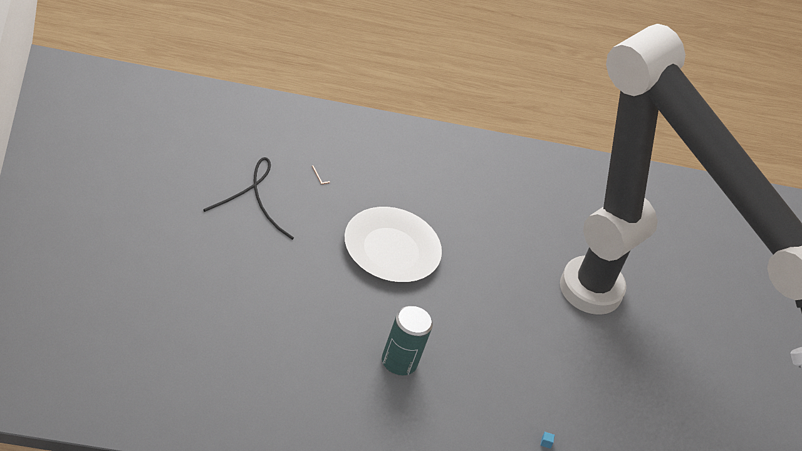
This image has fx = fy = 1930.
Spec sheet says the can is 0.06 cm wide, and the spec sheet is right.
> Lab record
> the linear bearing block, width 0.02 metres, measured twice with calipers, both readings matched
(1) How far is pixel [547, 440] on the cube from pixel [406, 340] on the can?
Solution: 0.3 metres.
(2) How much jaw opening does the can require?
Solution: Roughly 0.06 metres. The 0.06 cm figure must have the wrong number or unit.
